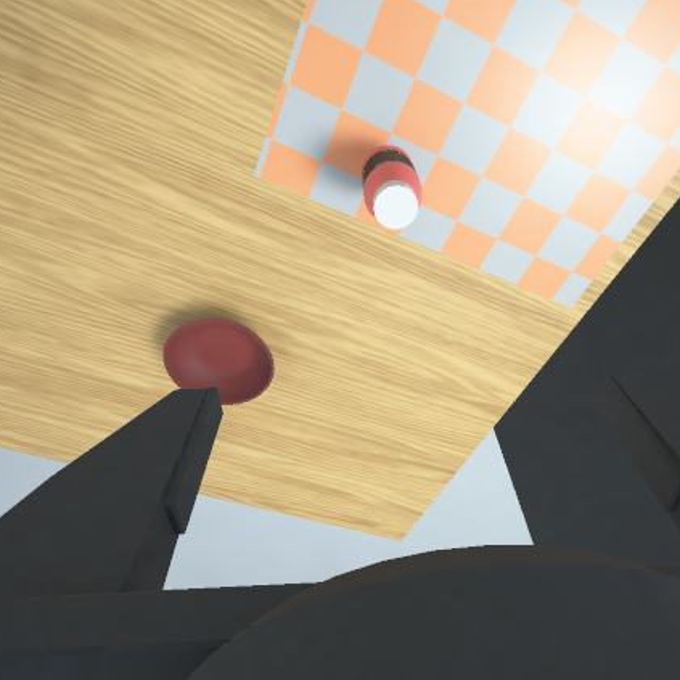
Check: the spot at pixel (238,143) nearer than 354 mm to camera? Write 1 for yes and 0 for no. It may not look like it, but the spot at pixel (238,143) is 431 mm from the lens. 0
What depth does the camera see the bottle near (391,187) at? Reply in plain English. 351 mm from the camera.
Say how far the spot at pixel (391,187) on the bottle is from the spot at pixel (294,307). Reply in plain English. Straight line: 209 mm.
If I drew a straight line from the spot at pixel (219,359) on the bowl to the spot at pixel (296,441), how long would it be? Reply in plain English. 160 mm
